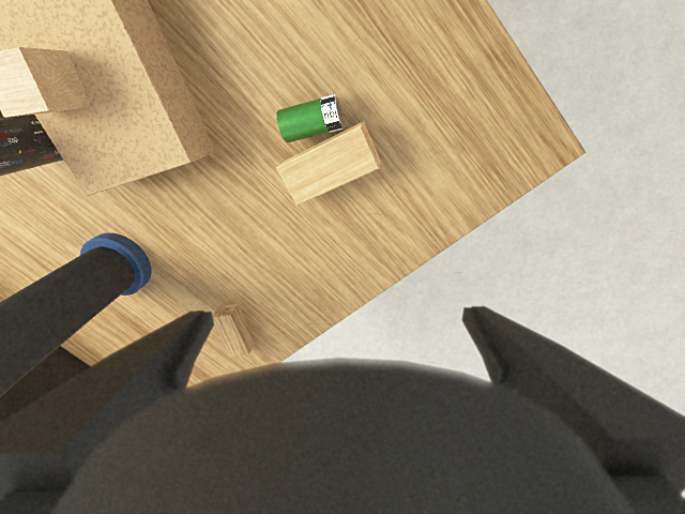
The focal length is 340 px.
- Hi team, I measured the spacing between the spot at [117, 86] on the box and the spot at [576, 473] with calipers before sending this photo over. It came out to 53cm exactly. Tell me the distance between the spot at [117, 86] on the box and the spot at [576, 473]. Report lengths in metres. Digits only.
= 0.53
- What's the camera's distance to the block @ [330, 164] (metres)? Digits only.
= 0.448
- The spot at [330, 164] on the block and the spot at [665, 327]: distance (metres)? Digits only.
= 2.096
